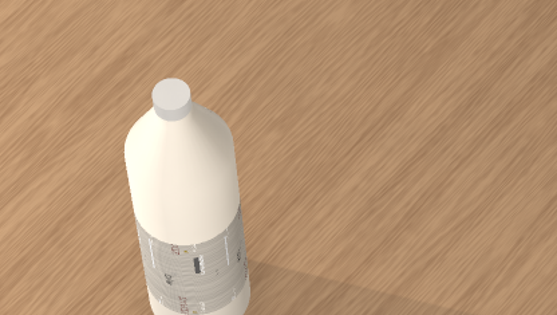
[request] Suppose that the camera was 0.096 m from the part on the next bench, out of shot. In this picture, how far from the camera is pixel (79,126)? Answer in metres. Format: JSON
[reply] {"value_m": 2.62}
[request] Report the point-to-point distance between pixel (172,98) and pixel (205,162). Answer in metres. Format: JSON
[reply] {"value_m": 0.07}
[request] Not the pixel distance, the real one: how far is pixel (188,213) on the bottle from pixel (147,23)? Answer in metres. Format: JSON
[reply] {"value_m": 0.39}
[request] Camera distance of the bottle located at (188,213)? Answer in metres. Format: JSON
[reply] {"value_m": 2.33}
